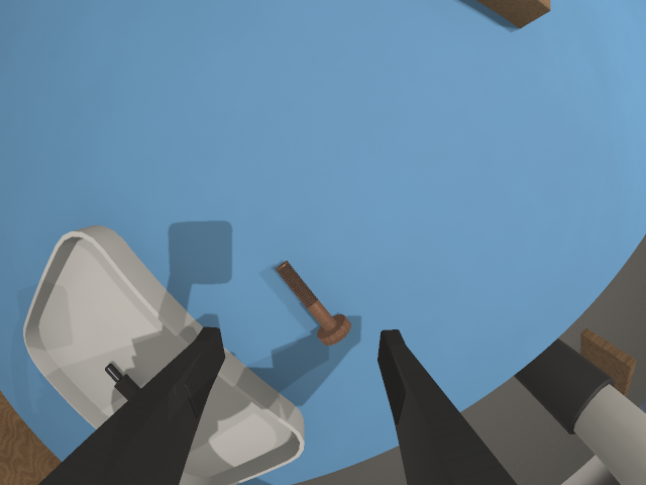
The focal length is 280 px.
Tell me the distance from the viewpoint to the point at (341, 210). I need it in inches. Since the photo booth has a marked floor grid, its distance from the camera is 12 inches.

12 inches

